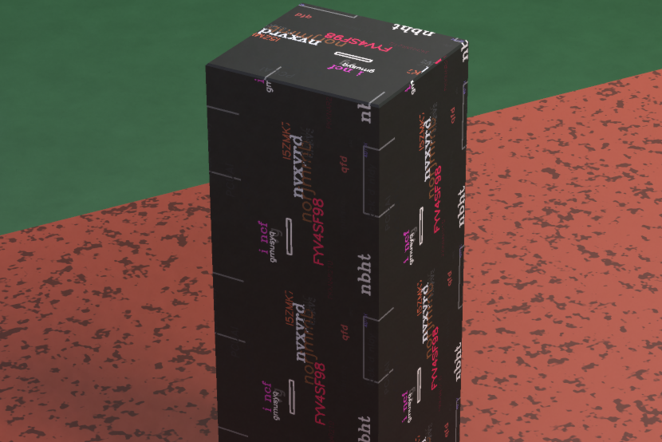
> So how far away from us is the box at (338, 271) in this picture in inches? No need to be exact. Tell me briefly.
Maybe 34 inches.
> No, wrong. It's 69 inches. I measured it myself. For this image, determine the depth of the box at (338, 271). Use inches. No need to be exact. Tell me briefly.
Depth: 69 inches.
